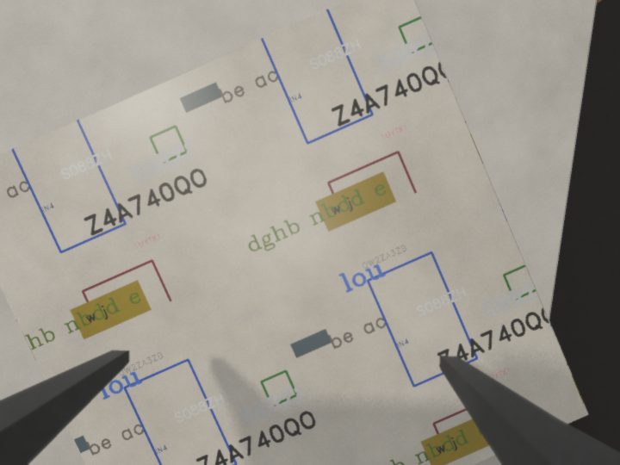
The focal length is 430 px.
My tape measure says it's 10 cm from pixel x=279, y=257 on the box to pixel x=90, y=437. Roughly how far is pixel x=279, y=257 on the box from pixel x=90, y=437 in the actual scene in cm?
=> 10 cm.
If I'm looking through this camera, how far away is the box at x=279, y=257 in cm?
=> 16.2 cm.
